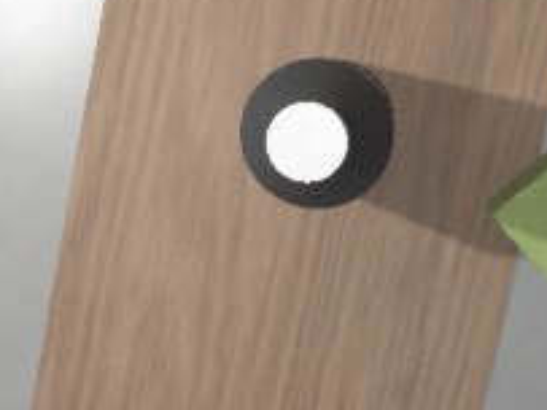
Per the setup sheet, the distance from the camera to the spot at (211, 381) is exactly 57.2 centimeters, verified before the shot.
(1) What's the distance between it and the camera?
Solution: 57.2 centimeters
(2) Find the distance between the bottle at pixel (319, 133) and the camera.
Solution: 39.3 centimeters
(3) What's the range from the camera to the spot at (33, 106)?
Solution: 56.4 centimeters
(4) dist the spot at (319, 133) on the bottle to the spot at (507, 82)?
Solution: 17.4 centimeters
